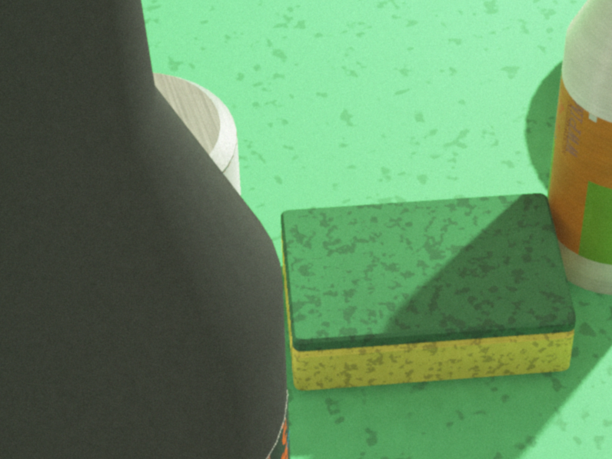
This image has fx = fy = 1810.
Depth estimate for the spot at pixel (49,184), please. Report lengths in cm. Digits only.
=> 32.8
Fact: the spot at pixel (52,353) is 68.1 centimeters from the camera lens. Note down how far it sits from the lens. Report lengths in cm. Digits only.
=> 68.1
